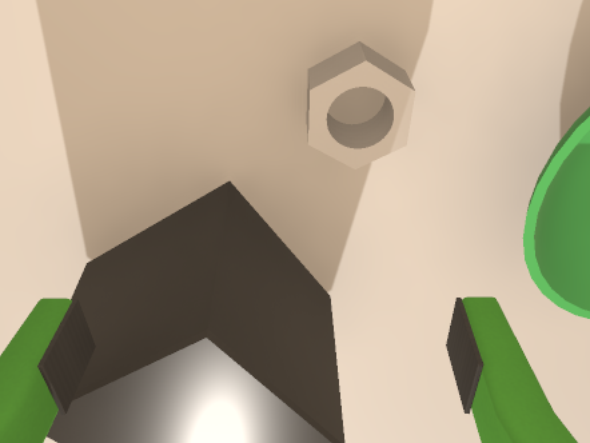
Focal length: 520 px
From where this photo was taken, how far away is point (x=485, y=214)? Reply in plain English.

Seen from the camera, point (x=485, y=214) lies at a depth of 165 millimeters.

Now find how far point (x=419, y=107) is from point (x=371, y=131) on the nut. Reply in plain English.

Going straight from point (x=371, y=131) on the nut to point (x=419, y=107) covers 16 millimeters.

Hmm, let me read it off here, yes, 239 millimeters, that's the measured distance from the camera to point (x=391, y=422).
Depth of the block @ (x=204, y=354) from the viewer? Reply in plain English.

In camera coordinates, the block @ (x=204, y=354) has a depth of 112 millimeters.

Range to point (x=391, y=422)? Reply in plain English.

The z-distance from the camera to point (x=391, y=422) is 239 millimeters.

